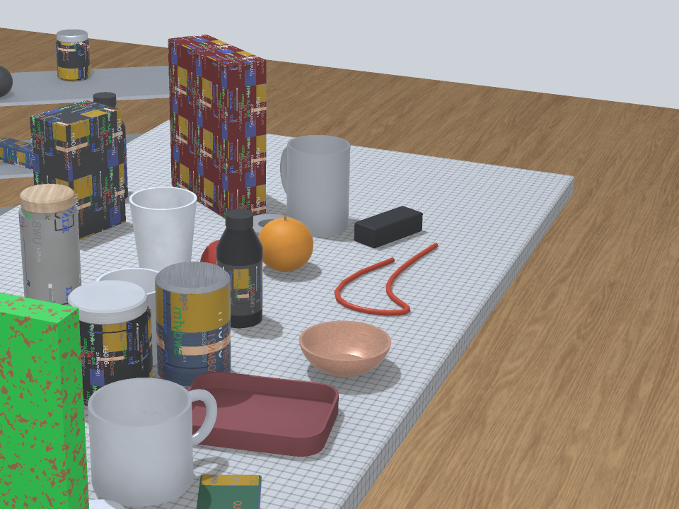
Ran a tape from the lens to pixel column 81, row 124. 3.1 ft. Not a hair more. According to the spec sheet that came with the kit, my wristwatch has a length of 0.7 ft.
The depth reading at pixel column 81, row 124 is 3.1 ft.
